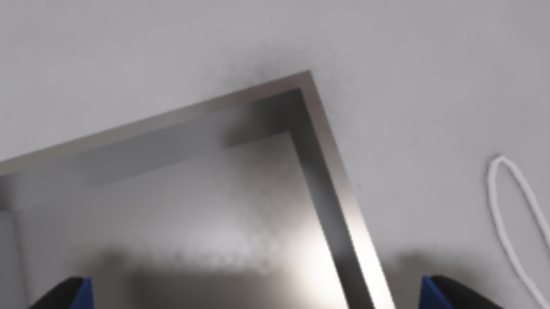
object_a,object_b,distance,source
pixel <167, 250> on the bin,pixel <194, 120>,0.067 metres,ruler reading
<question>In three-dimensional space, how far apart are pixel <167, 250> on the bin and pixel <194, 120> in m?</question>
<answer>0.067 metres</answer>
